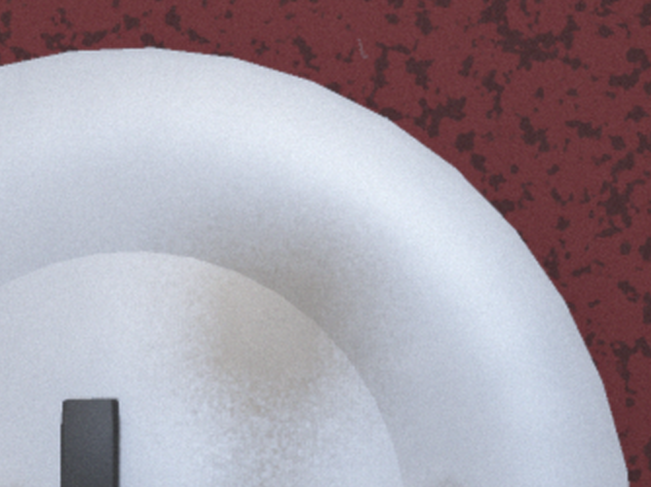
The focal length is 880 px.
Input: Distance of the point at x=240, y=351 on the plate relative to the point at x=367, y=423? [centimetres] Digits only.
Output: 3.7
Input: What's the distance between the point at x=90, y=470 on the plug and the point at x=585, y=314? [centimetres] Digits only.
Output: 13.3
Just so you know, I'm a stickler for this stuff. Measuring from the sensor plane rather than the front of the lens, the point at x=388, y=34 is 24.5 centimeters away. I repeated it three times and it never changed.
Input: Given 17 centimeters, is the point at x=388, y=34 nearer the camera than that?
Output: No.
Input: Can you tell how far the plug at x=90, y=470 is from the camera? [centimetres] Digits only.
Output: 21.2
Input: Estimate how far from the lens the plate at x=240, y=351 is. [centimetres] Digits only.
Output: 22.6
